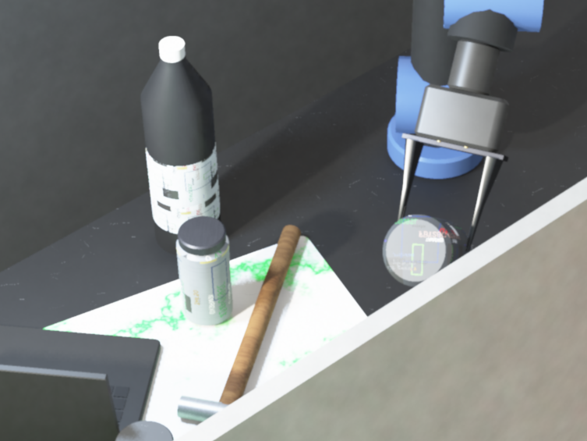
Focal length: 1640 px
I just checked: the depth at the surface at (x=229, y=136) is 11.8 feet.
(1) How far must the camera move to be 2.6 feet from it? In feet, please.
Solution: 9.2
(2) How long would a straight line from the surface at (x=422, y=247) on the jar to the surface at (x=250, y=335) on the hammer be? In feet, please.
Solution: 1.1
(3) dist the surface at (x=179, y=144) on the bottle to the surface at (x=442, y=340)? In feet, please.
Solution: 2.8
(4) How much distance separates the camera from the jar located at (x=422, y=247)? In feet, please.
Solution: 8
